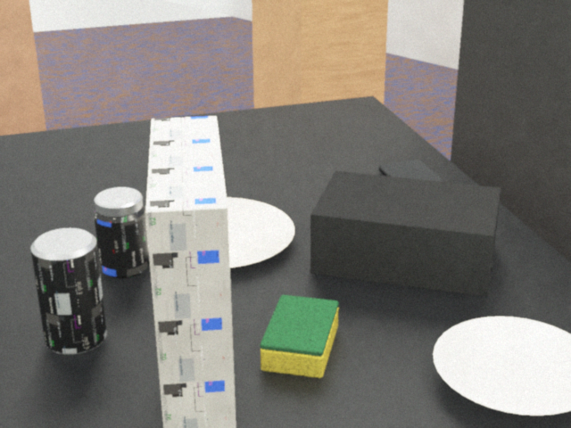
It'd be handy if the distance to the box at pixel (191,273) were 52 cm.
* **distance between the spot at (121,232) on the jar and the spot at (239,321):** 18 cm
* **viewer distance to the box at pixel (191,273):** 69.7 cm
